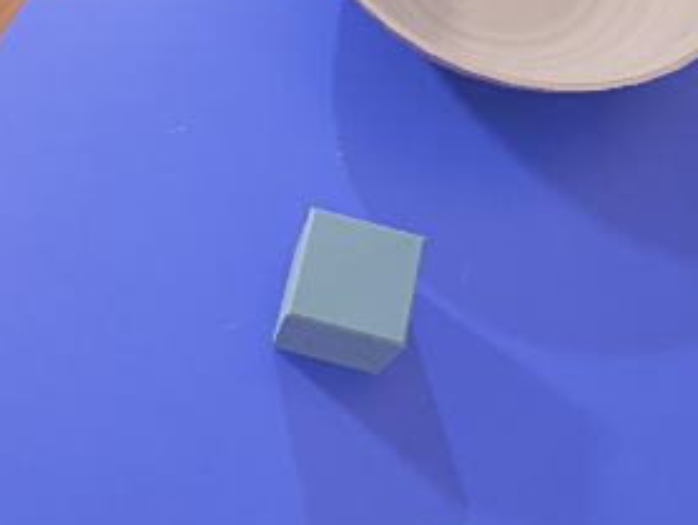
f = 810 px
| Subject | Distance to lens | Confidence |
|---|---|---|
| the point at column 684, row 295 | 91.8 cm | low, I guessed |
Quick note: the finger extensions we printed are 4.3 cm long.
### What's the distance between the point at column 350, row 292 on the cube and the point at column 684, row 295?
14.7 cm

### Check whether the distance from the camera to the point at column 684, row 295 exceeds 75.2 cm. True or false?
false

